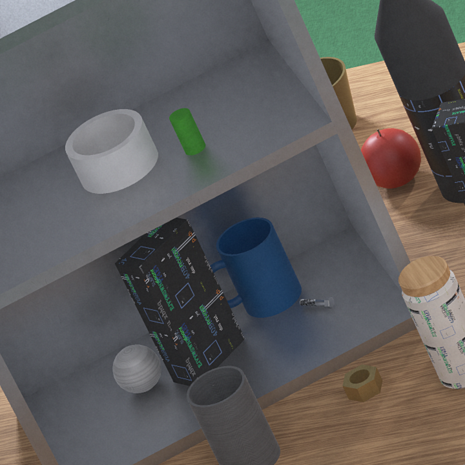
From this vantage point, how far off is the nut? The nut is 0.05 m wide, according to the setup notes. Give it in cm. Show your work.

Real size: about 5.0 cm (as stated)
Edge pixels: (345, 391), (379, 374)
Apparent size = sqrt((379 - 345)^2 + (391 - 374)^2) = 38 px
Focal length: about 3850 px
Depth = focal length * real size / apparent size = 3850 * 5.0 / 38 = 506.6 cm
